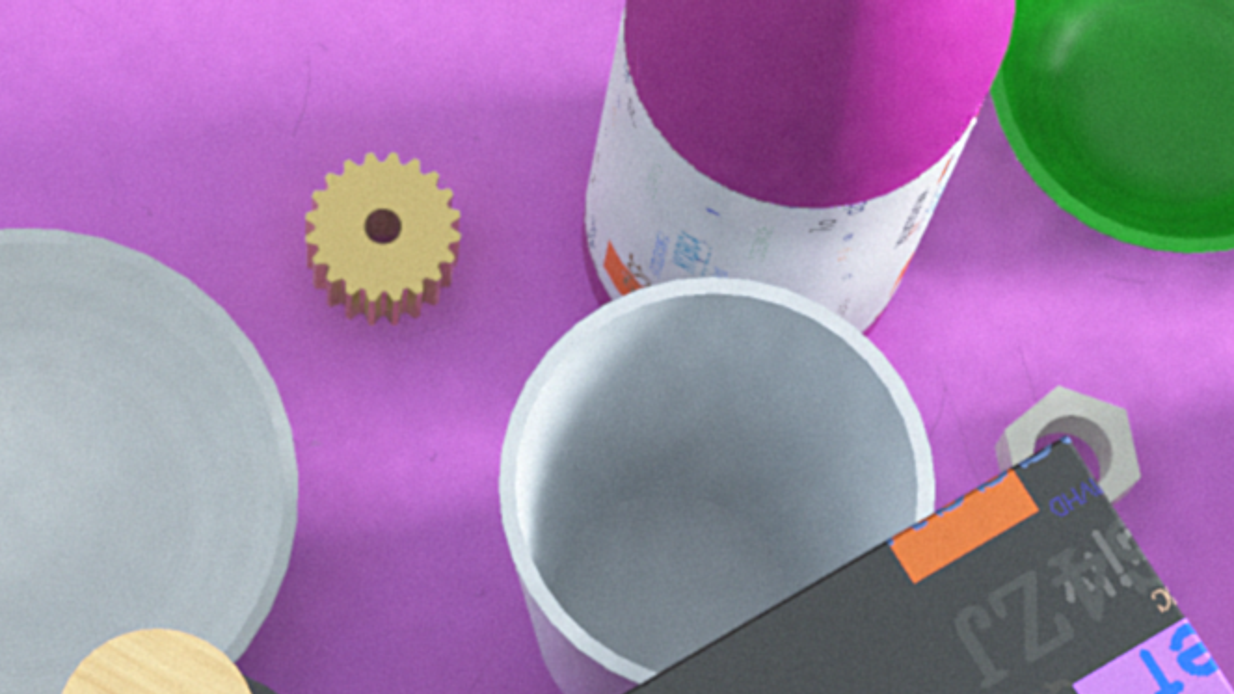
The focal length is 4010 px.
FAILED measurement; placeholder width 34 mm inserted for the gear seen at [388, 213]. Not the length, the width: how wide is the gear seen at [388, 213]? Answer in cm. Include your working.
Depth ≈ 83.9 cm
Endpoints: (306, 239), (458, 239)
Span in pixels = 458 − 306 = 152 px
True span = depth × span in pixels ÷ focal length = 83.9 × 152 ÷ 4010 = 3.2 cm
